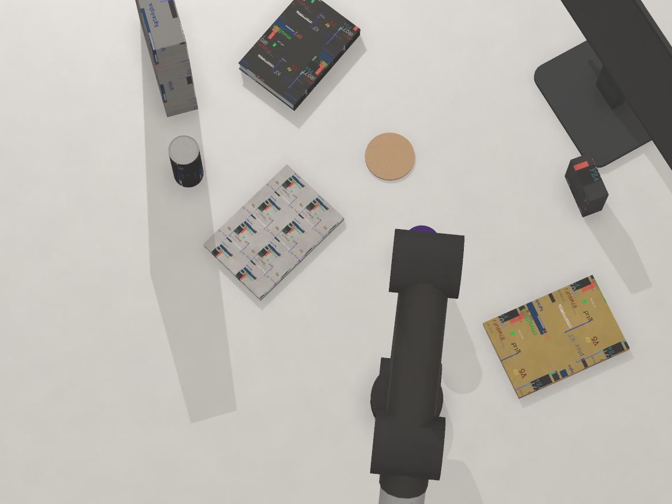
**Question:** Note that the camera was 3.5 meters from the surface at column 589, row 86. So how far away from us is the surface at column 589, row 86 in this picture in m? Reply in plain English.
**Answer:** According to the information above, 3.5 meters.

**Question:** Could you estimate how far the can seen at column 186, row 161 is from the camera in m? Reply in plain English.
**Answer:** The camera is 3.33 meters from the can seen at column 186, row 161.

